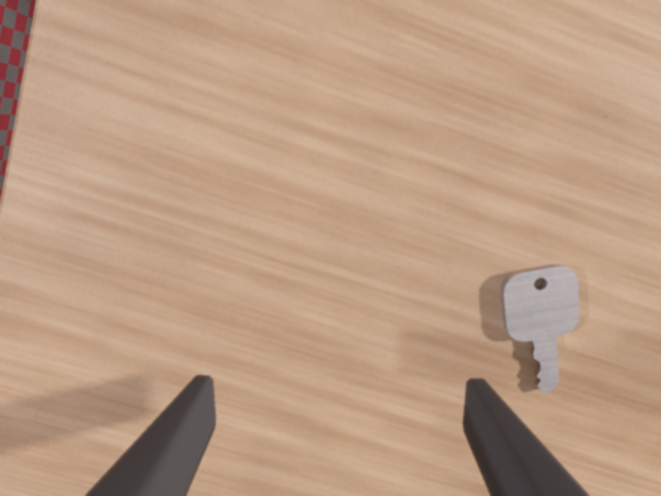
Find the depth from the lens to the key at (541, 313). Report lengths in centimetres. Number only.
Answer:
13.5
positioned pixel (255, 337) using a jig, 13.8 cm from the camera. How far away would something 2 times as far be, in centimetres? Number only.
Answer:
27.6
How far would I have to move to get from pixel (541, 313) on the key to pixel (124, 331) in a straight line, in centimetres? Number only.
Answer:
12.7
